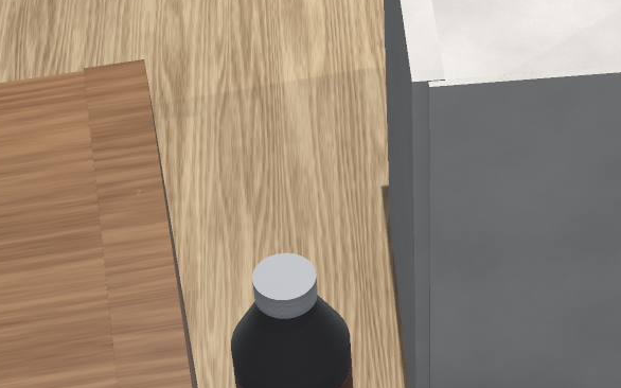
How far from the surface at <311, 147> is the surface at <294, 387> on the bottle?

0.302 m

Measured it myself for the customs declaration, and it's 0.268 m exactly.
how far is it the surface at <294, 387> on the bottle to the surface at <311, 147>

0.268 m

